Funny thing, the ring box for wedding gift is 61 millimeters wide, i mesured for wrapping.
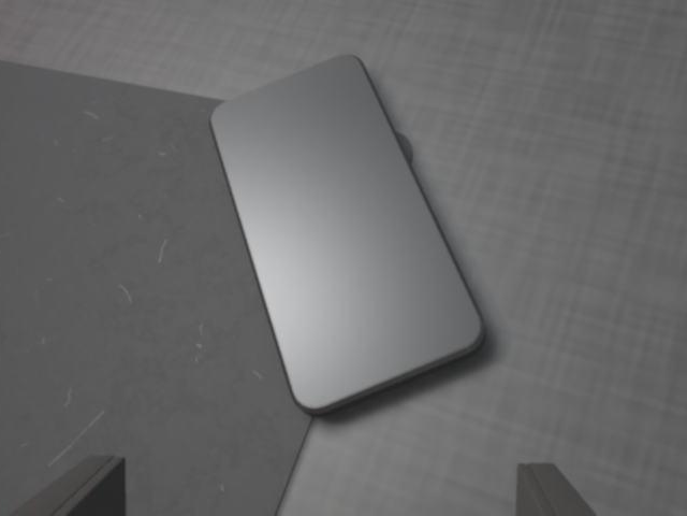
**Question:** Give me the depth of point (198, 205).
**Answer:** That's 295 millimeters.

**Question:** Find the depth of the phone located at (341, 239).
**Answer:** Somewhere near 263 millimeters.

